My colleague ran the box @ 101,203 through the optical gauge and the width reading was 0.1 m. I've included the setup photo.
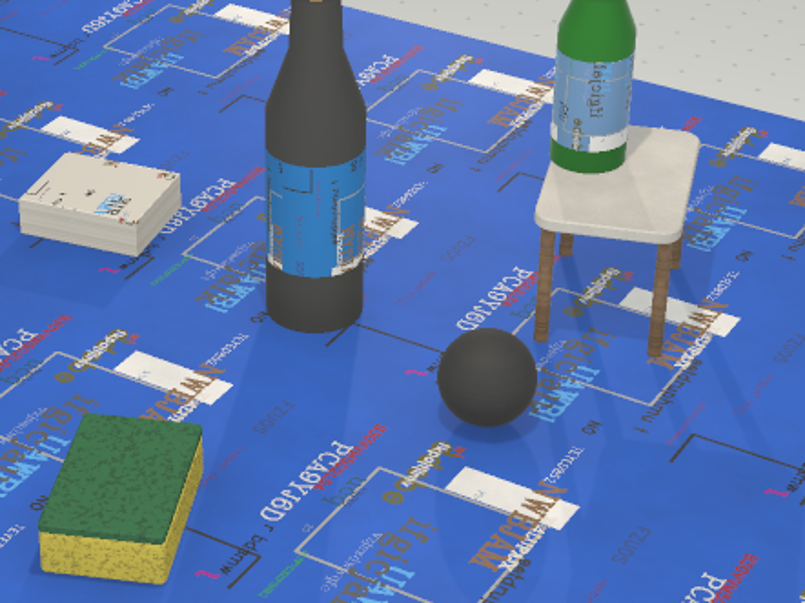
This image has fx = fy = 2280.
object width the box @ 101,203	0.1 m
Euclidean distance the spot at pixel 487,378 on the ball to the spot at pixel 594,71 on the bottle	0.2 m
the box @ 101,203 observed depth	1.6 m
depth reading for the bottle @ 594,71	1.4 m
